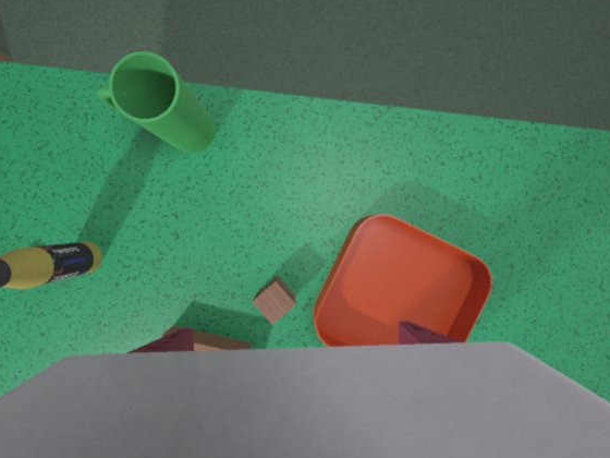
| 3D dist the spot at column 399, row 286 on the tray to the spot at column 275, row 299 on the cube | 0.18 meters. |
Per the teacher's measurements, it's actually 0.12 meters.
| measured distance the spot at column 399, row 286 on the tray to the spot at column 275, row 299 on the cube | 0.12 meters. |
